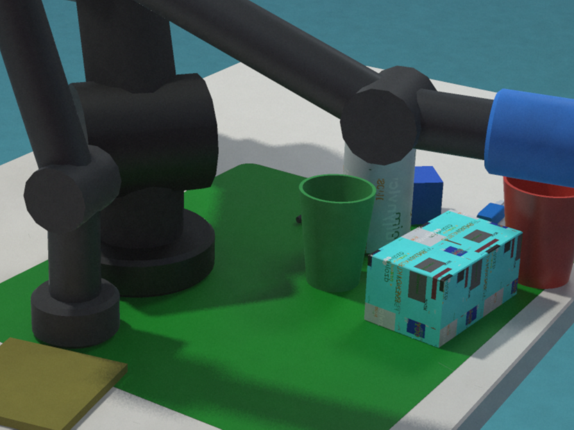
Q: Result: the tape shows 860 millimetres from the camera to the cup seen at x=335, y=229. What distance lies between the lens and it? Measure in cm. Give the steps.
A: Distance = 86.0 cm (as stated)
No estimate is needed, so the answer is 86.0 cm.
